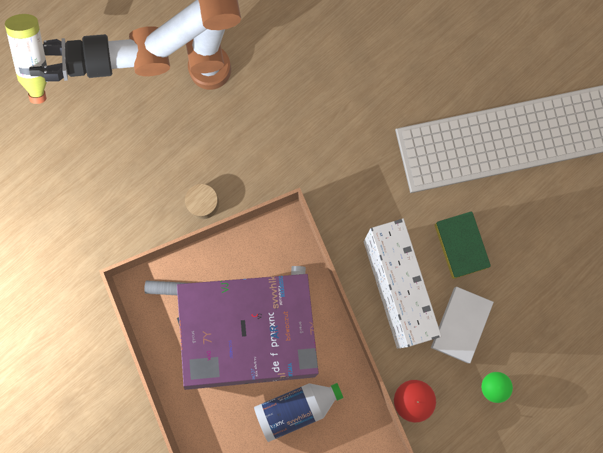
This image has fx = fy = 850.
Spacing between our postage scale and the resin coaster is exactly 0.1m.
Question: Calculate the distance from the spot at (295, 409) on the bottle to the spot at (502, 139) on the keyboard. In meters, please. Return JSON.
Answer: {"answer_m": 0.7}

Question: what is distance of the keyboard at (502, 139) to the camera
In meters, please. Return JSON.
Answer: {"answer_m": 1.7}

